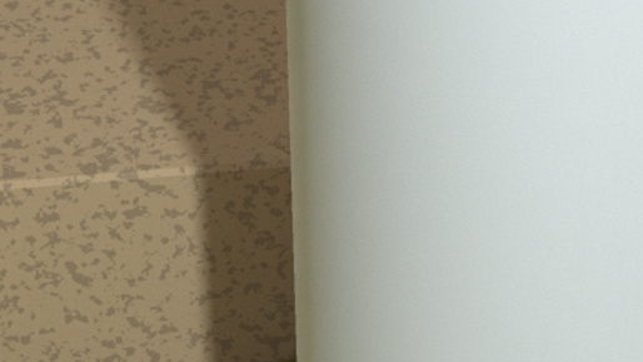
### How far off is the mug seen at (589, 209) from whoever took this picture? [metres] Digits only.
0.366

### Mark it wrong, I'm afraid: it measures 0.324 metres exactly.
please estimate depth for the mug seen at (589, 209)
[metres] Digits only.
0.324

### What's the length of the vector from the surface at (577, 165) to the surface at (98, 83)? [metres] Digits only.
0.107

